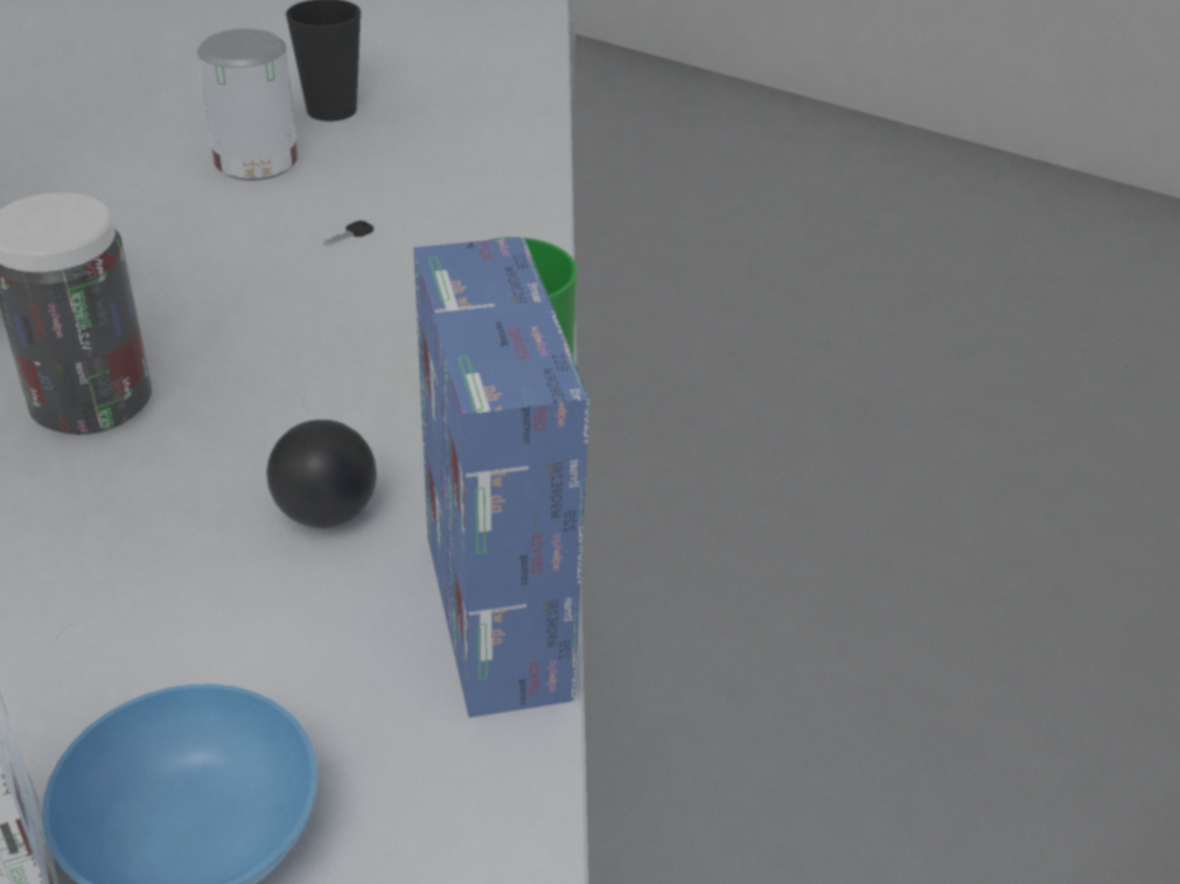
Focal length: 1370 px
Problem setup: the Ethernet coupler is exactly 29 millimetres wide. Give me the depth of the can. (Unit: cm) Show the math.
True size ~ 7.2 cm
Edges: (205, 109), (291, 100)
Size in the image = sqrt((291 - 205)**2 + (109 - 100)**2) = 86 px
Distance = focal length * true size / size in the image = 1370 * 7.2 / 86 = 114.7 cm
